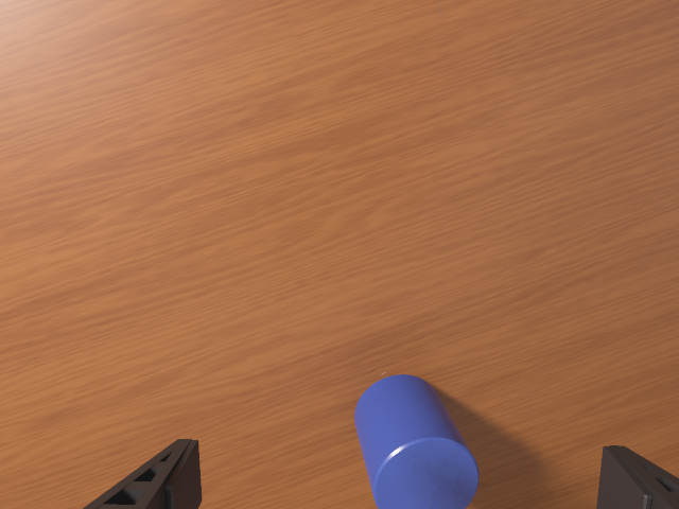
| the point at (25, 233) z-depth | 21.9 cm |
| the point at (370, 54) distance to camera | 21.7 cm |
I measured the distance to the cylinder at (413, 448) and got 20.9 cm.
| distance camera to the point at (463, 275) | 25 cm |
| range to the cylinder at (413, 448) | 20.9 cm |
